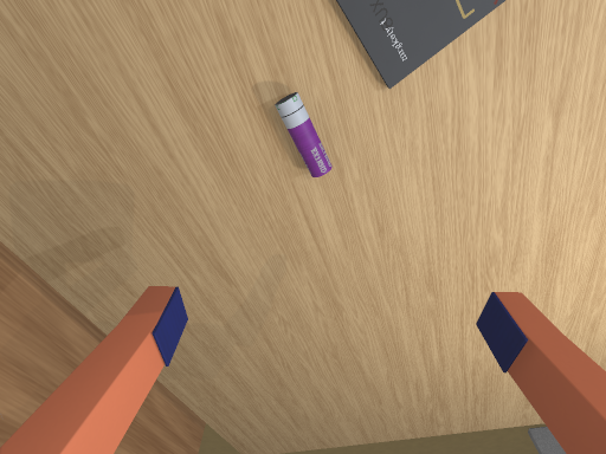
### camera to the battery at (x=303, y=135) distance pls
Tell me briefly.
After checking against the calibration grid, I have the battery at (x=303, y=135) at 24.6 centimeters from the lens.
Depth: 24.6 centimeters.

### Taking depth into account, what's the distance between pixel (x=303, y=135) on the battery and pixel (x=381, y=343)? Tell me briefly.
33.4 centimeters

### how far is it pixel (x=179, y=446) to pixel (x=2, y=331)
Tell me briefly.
I get 47 centimeters.

